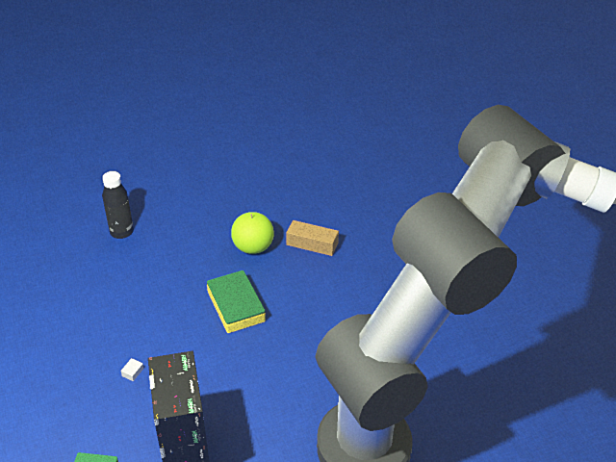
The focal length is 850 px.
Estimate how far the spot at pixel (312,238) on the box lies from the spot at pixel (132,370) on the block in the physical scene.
15.8 in

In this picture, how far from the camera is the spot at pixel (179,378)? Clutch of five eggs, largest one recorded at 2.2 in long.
43.9 in

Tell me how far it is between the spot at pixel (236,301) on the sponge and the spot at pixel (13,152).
26.3 in

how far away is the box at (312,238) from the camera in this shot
59.4 in

